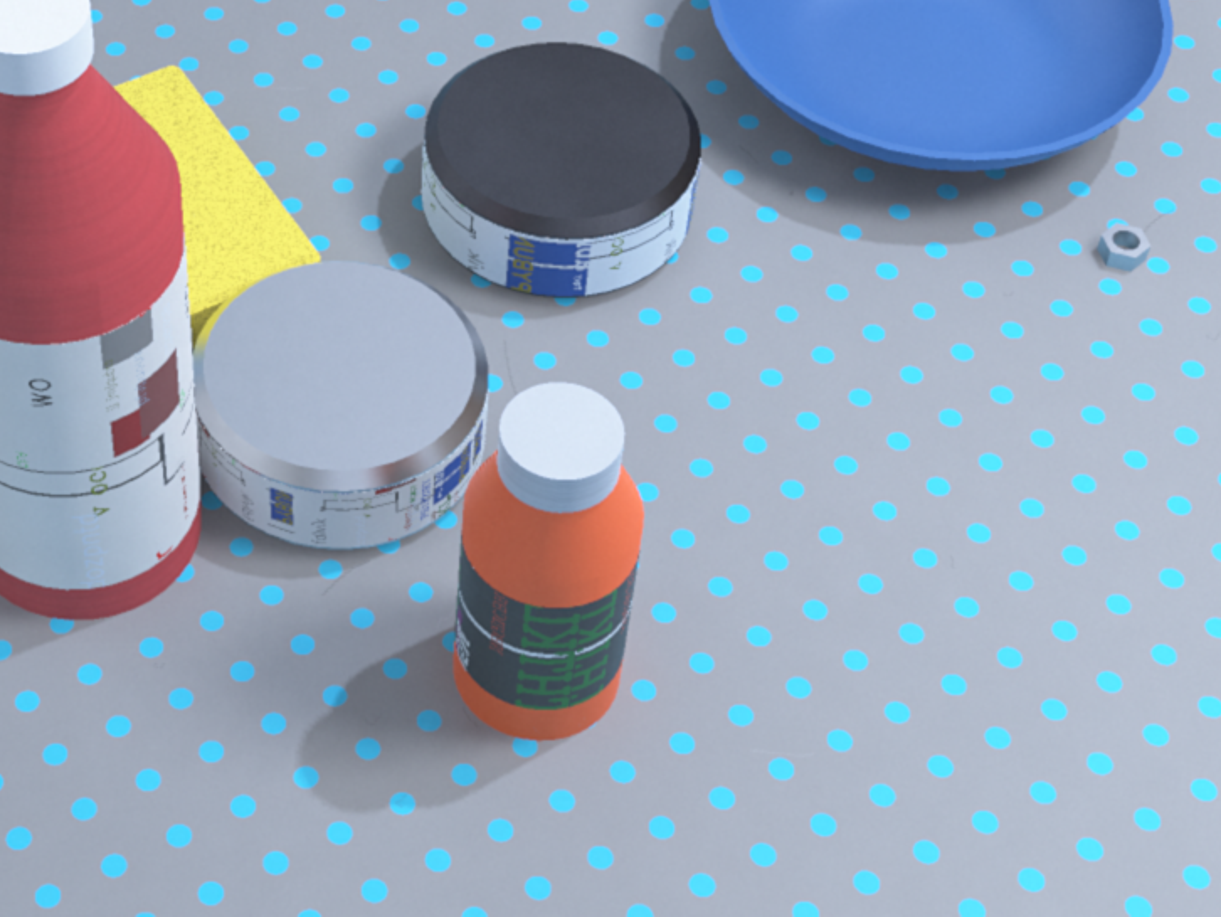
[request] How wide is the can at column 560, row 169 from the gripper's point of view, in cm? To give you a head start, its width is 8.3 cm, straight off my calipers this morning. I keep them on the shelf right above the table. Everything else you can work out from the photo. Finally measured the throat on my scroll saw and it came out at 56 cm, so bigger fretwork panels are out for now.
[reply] 8.3
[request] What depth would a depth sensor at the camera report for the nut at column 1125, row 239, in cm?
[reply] 78.9
